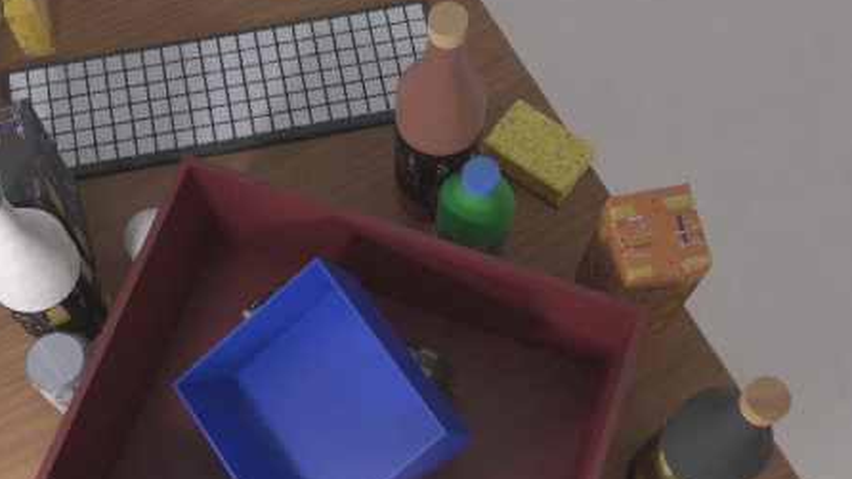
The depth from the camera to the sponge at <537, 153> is 45.2 in.
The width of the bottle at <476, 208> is 2.4 in.
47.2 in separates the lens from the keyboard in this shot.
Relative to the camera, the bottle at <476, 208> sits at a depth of 39.2 in.
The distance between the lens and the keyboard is 47.2 in.
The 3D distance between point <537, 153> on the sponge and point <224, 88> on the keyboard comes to 12.4 in.
